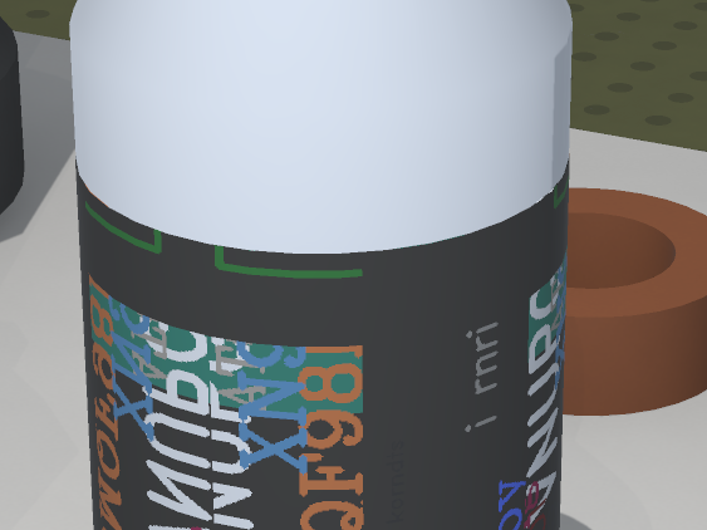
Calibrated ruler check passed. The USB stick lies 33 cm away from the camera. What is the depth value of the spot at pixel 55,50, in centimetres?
around 66.5 cm

